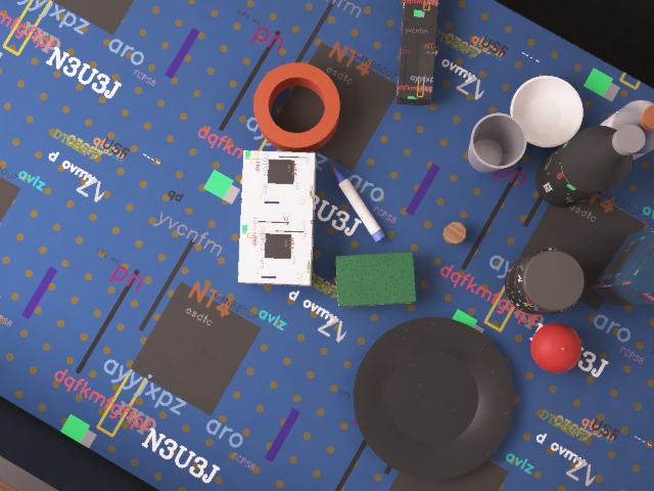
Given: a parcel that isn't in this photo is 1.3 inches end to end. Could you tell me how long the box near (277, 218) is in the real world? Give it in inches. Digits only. 6.9
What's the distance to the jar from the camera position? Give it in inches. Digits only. 45.9
